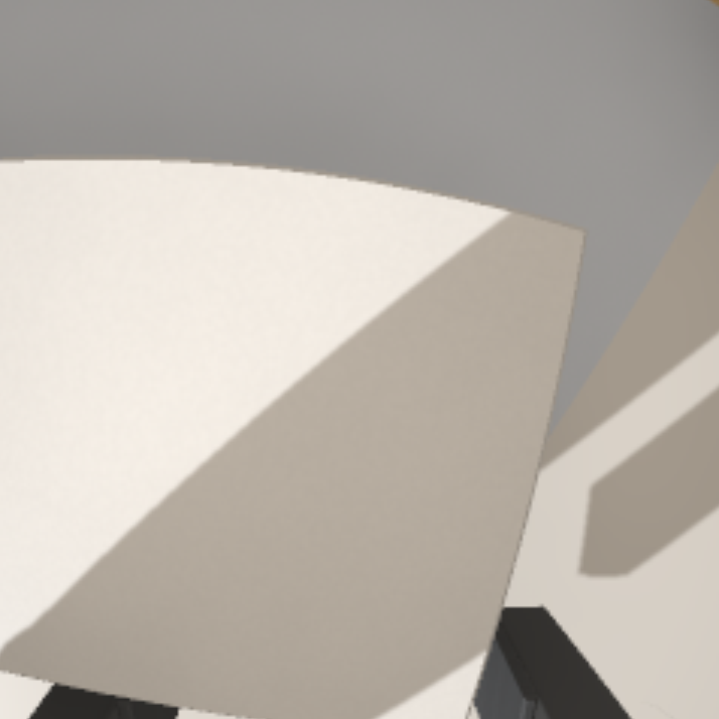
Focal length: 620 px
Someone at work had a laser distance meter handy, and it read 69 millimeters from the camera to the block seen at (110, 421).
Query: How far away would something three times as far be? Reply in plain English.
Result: Going by the figure you gave, it's 207 millimeters.
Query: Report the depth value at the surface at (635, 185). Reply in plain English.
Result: The camera is 136 millimeters from the surface at (635, 185).
